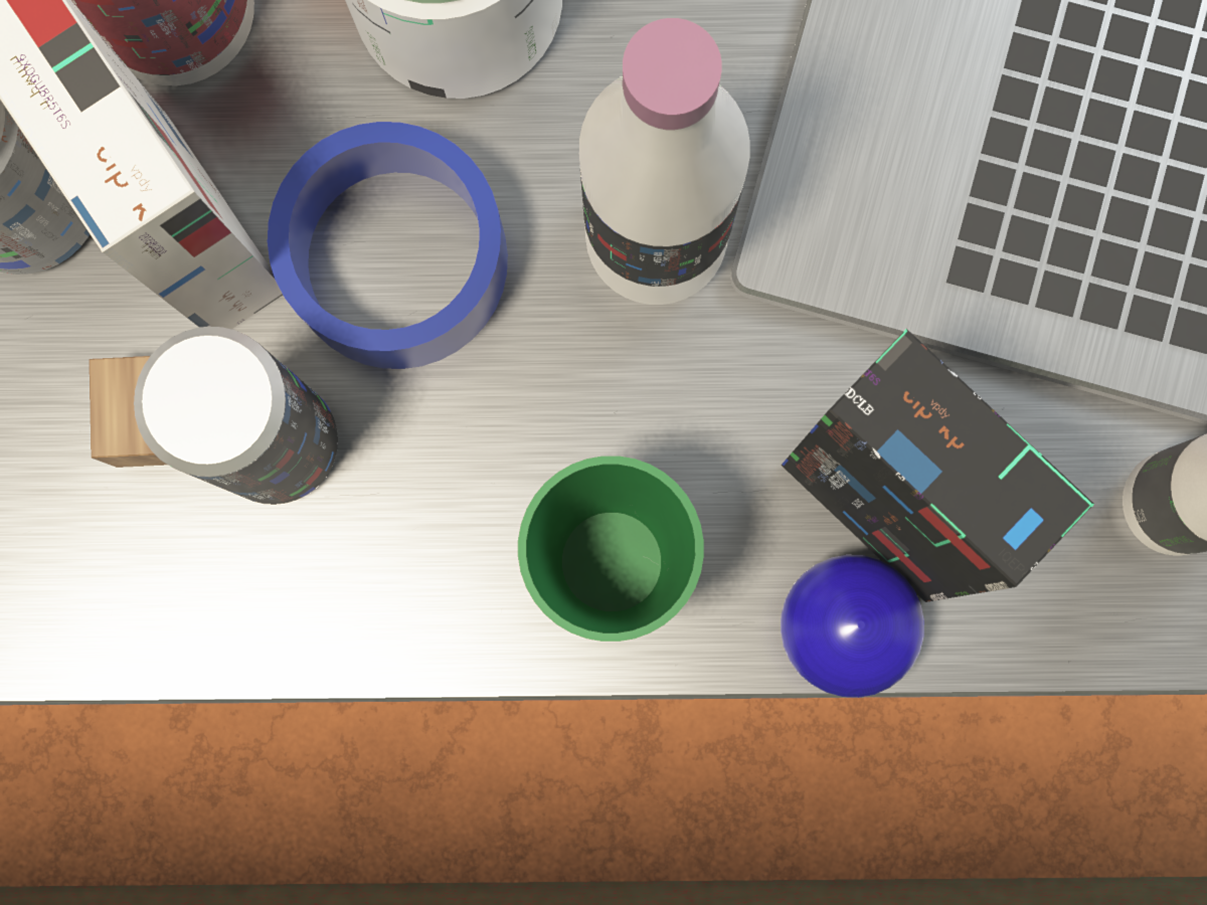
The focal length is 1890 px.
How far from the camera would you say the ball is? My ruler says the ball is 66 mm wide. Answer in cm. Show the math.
Physical size ≈ 6.6 cm (from the question)
Endpoints: (781, 626), (923, 626)
Size in pixels = 923 − 781 = 142 px
Distance from the camera = focal length × physical size ÷ size in pixels = 1890 × 6.6 ÷ 142 = 87.8 cm
